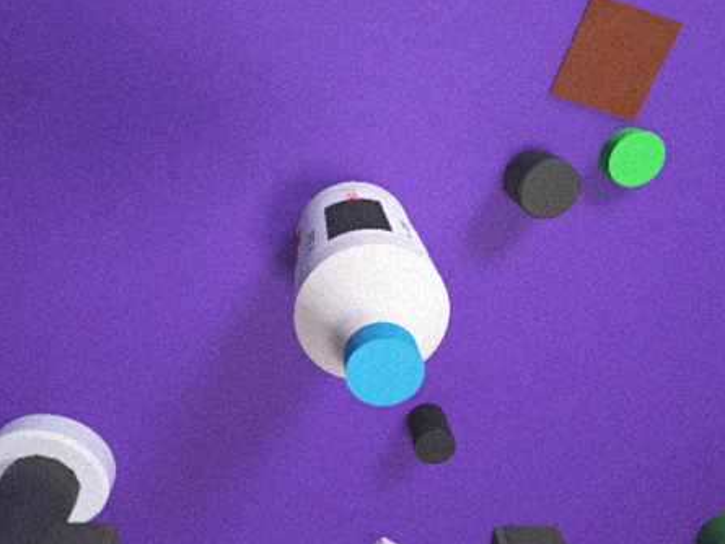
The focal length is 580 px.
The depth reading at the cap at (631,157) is 34 cm.
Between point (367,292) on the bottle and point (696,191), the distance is 24 cm.
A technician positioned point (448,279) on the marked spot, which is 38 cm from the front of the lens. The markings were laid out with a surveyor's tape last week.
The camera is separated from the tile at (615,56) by 33 cm.
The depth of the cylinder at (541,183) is 33 cm.
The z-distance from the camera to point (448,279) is 38 cm.
